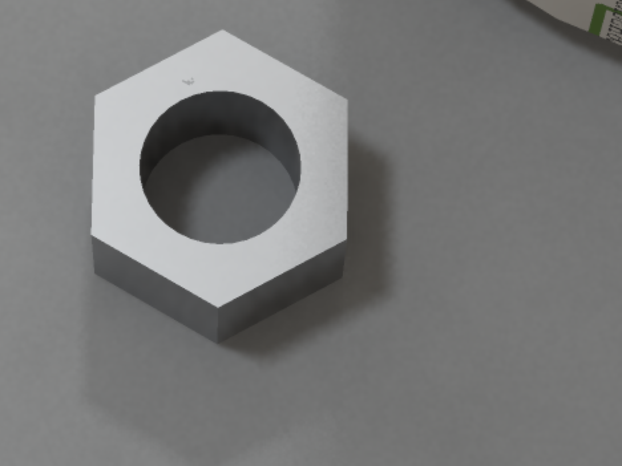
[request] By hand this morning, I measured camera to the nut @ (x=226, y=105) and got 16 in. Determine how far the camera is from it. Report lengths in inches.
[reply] 16 in
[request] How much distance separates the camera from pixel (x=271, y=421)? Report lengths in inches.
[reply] 16 in
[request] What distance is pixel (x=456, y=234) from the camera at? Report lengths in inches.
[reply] 16.3 in
